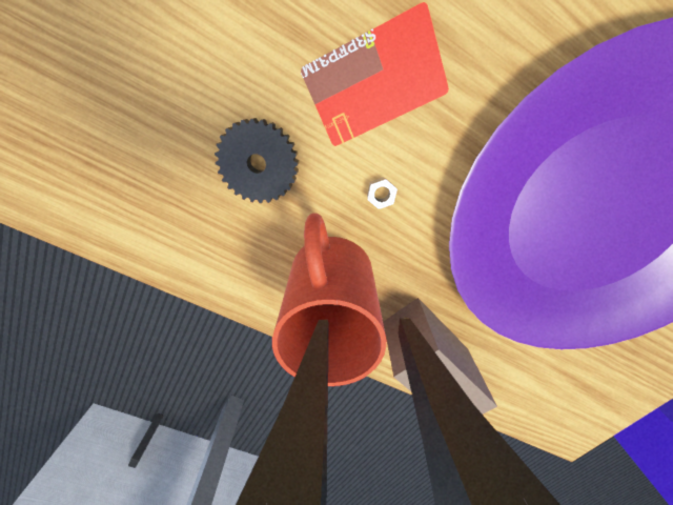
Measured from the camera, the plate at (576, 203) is 9.4 in away.
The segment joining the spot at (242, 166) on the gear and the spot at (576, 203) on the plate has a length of 10 in.
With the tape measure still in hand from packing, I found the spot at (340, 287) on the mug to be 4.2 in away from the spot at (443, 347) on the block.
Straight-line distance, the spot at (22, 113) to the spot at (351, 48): 9 in.
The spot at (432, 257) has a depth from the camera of 10.3 in.
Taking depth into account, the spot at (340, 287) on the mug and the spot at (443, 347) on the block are 4.2 in apart.
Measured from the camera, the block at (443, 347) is 9.3 in away.
